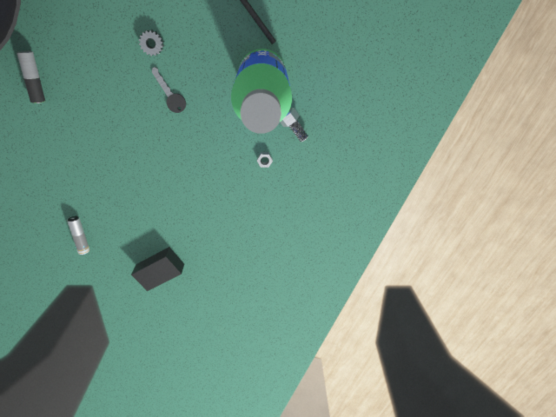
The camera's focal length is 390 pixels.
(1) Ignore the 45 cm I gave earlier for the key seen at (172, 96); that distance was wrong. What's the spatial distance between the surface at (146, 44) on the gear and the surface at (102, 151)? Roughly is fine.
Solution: 14 cm.
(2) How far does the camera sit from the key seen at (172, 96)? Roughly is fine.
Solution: 42 cm.
